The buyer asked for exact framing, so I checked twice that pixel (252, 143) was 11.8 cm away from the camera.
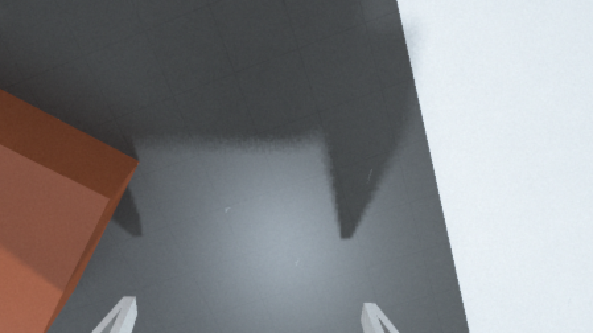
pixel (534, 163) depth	13.1 cm.
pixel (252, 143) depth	11.8 cm.
